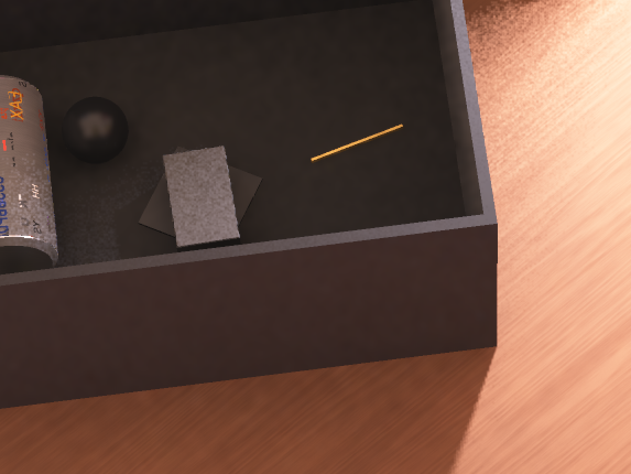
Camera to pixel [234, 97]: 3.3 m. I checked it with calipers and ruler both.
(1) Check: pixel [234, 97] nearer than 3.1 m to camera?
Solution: no
